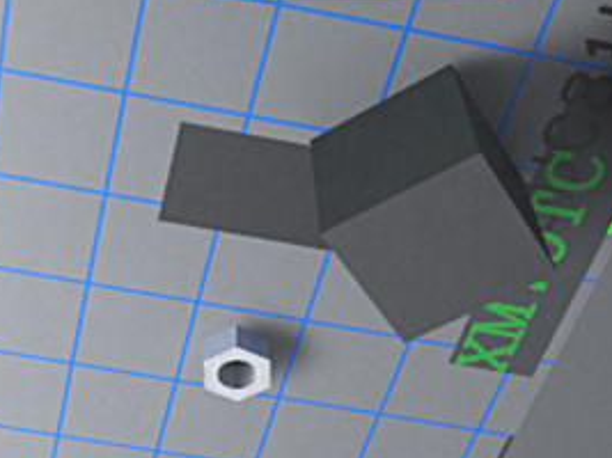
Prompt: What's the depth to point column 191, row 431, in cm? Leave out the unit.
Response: 50.1

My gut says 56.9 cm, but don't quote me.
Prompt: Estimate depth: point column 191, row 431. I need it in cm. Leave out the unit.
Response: 50.1

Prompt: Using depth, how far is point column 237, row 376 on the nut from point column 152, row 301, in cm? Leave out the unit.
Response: 4.9

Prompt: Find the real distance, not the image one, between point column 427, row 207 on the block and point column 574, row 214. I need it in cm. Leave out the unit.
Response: 9.7

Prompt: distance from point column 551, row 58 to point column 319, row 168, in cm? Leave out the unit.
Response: 8.6

